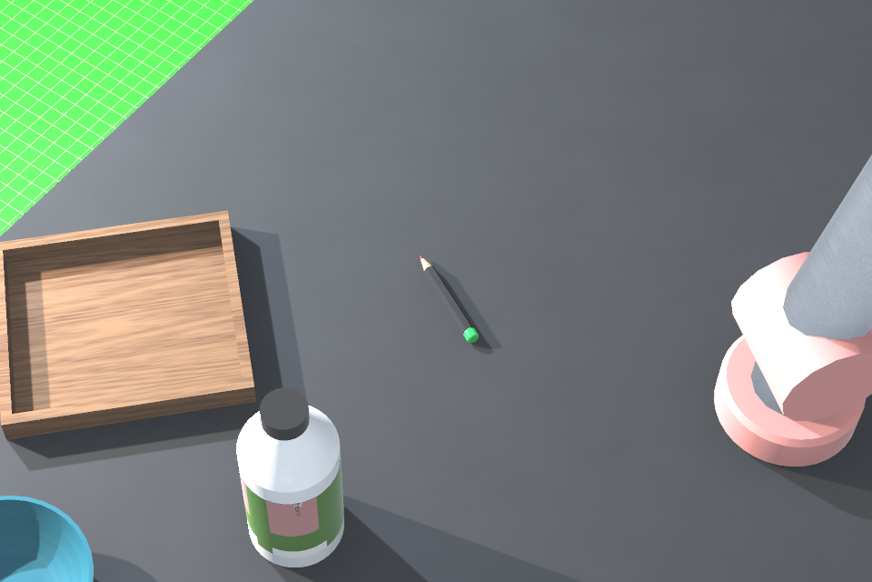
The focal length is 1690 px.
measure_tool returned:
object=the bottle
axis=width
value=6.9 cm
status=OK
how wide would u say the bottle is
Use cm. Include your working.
Physical size = 6.9 cm, as given
There's nothing to calculate: the width is 6.9 cm.
